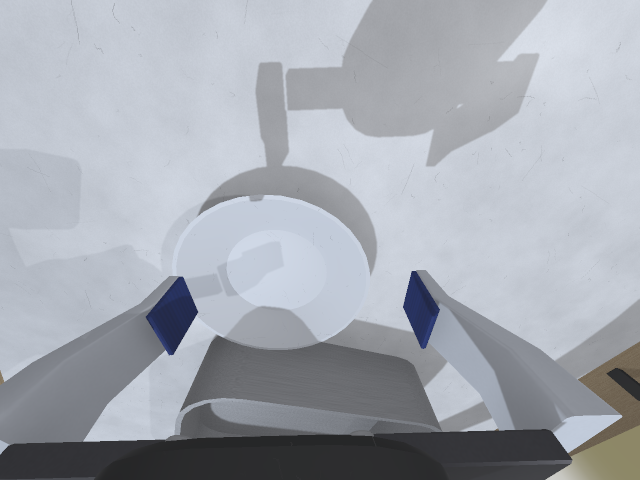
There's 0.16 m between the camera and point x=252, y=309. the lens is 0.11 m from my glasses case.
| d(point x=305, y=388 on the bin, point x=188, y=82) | 0.19 m |
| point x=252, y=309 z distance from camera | 0.16 m |
